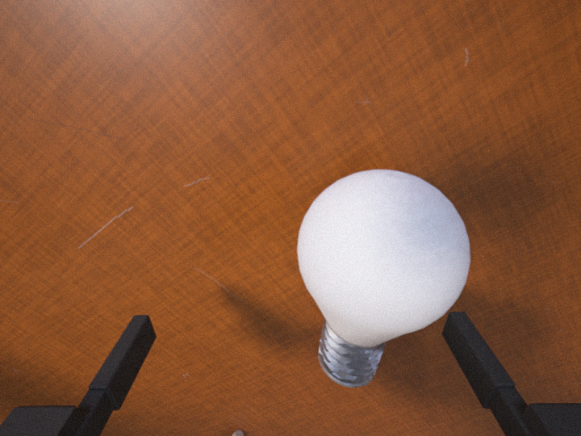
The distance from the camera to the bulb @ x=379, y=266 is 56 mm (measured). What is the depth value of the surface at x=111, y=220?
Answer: Roughly 99 mm.
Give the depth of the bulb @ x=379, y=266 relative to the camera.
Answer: 56 mm.
